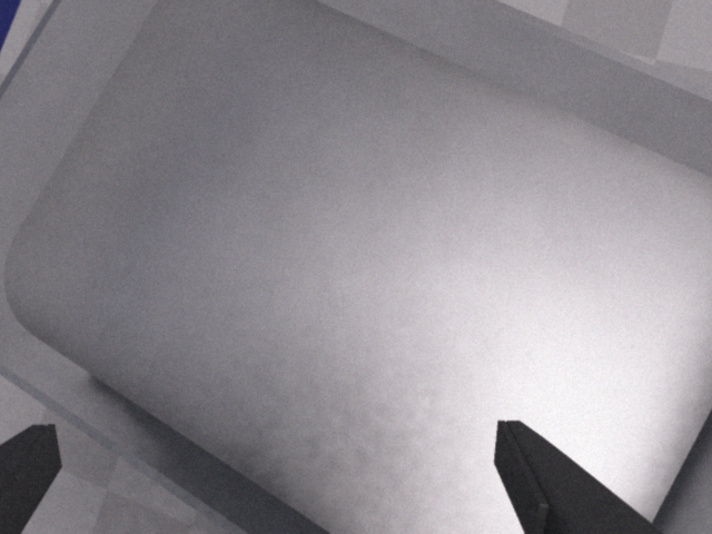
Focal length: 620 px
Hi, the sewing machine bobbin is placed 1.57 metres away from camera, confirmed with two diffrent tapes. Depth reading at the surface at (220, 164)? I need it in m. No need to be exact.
0.25 metres.

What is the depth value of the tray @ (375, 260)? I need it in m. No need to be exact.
0.24 metres.

